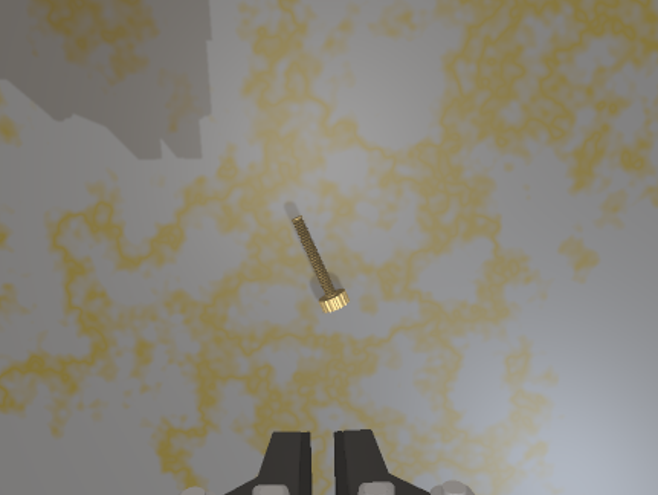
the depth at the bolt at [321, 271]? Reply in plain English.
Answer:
Looks like 0.252 metres.
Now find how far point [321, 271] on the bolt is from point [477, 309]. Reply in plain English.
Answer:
roughly 0.068 metres
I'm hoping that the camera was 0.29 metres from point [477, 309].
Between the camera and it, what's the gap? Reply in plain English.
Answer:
Point [477, 309] sits about 0.265 metres away.
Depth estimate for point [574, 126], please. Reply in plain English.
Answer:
Close to 0.252 metres.
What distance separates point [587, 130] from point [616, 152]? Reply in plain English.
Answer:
Somewhere around 0.015 metres.
